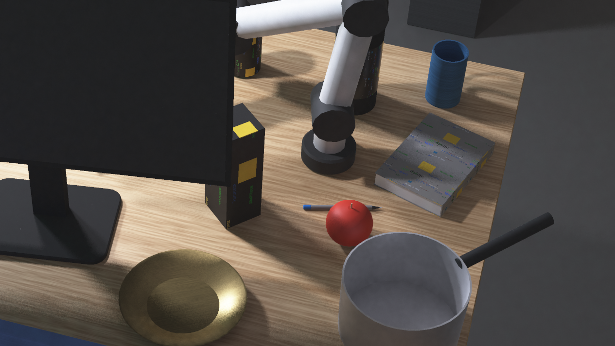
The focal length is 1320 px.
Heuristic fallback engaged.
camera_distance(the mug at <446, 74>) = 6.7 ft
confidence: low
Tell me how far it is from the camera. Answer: 8 ft
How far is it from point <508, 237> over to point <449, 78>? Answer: 1.5 ft
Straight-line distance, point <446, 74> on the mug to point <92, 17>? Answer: 2.5 ft
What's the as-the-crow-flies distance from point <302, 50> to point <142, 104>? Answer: 2.1 ft
